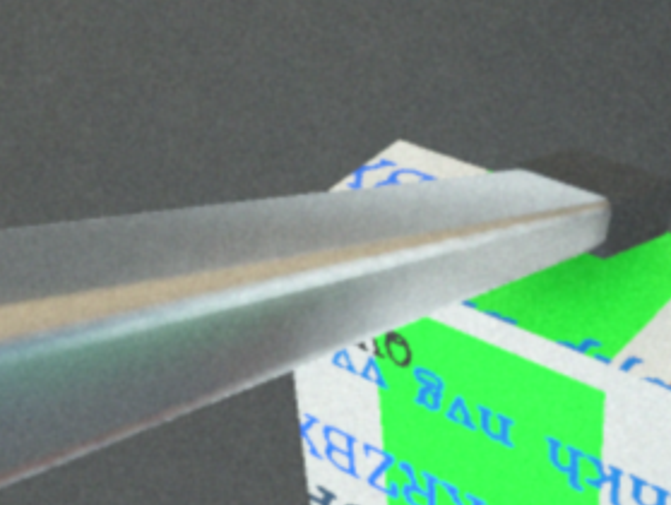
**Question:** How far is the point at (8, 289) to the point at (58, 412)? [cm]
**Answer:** Approx. 1 centimeter

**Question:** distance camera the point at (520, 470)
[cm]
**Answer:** Approx. 19.2 centimeters

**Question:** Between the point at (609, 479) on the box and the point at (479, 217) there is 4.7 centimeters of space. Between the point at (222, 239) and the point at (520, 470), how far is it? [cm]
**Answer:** Approx. 8 centimeters

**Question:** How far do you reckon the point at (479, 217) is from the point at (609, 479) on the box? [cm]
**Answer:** 4.7 centimeters

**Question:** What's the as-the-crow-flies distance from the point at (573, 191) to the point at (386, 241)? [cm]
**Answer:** Approx. 4.6 centimeters

